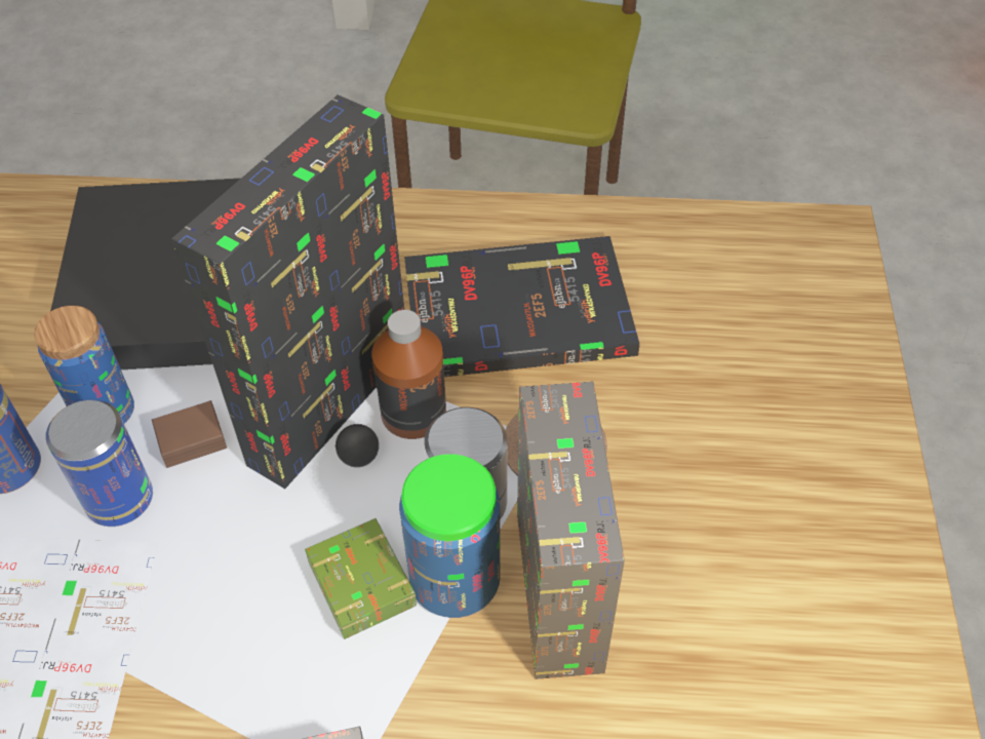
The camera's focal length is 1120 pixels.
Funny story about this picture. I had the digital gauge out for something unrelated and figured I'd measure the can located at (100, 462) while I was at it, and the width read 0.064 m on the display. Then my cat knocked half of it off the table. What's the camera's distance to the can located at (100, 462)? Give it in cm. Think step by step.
Real span = 6.4 cm (your figure)
Edge pixels: (67, 480), (134, 446)
Apparent span = √((134 − 67)² + (480 − 446)²) = 75 px
Distance = focal length × real span ÷ apparent span = 1120 × 6.4 ÷ 75 = 95.6 cm
